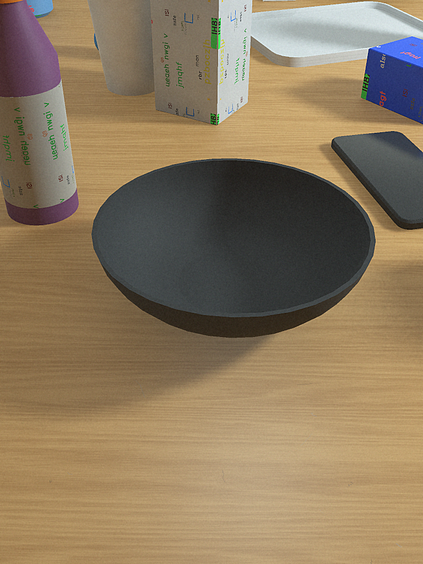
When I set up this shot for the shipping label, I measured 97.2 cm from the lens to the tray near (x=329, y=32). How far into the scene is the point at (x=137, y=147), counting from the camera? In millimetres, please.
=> 671
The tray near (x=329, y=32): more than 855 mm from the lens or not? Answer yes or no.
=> Yes.
